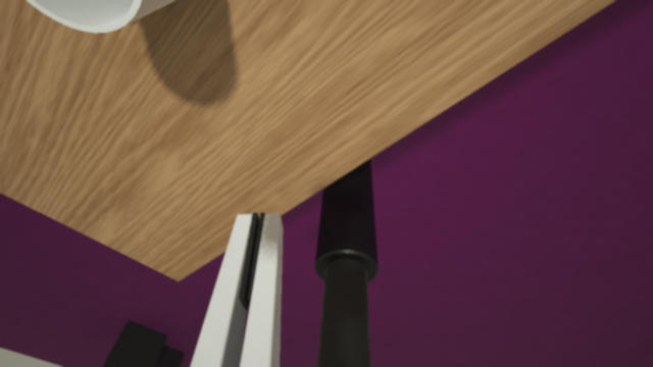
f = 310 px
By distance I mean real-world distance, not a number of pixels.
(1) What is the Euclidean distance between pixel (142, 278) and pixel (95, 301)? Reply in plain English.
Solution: Roughly 60.3 cm.
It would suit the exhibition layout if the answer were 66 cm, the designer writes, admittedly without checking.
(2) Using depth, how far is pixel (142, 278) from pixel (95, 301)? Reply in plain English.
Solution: roughly 60.3 cm
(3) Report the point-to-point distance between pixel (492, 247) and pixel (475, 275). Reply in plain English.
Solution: I'd say 25.9 cm.
